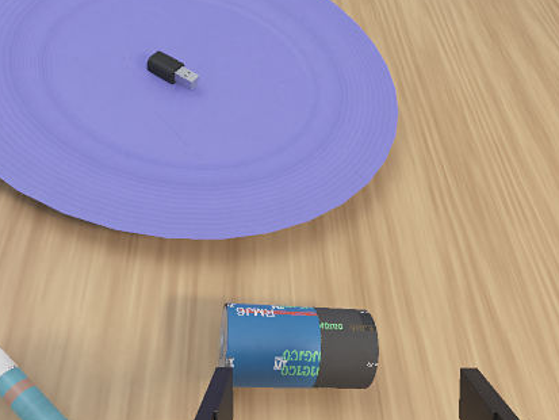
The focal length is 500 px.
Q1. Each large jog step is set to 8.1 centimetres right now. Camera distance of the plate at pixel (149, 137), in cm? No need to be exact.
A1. 27 centimetres

